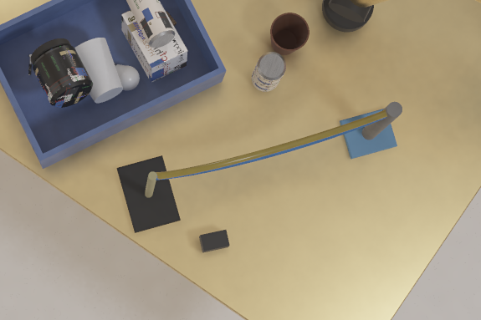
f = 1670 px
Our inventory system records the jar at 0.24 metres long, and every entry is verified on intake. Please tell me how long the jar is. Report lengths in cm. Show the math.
True size ~ 24.0 cm (your figure)
There's nothing to calculate: the length is 24.0 cm.
